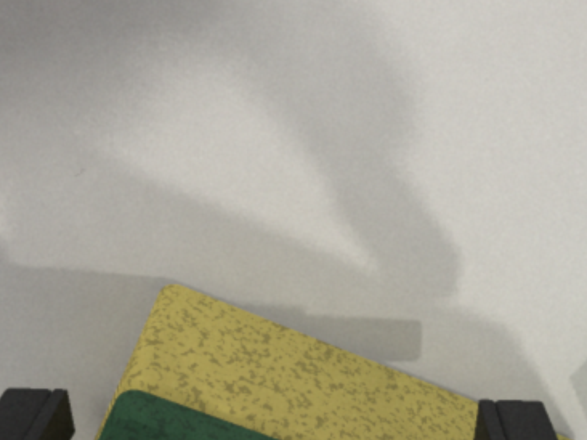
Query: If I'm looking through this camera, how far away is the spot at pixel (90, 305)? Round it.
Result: approximately 13 cm
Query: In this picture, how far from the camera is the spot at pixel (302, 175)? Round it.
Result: approximately 12 cm
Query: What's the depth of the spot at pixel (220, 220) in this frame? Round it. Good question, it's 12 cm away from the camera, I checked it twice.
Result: 12 cm
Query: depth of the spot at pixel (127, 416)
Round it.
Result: approximately 9 cm
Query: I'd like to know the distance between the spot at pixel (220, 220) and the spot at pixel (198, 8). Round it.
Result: approximately 4 cm
